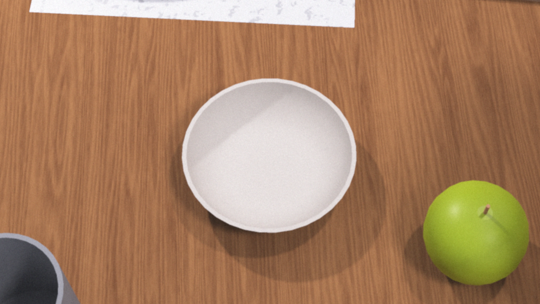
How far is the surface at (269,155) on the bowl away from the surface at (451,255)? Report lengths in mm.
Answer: 158 millimeters.
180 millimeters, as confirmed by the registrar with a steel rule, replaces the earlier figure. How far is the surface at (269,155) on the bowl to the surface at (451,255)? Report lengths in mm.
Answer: 180 millimeters.
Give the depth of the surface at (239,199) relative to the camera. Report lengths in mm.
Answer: 765 millimeters.
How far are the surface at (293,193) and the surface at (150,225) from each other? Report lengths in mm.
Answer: 119 millimeters.
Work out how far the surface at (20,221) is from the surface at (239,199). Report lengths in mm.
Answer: 176 millimeters.
